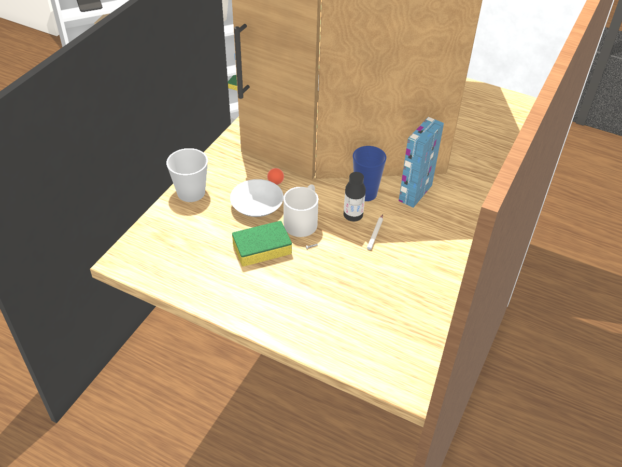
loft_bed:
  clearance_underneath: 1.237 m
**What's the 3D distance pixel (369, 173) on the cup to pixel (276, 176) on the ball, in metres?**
0.22 metres

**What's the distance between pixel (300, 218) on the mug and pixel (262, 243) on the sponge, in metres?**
0.1 metres

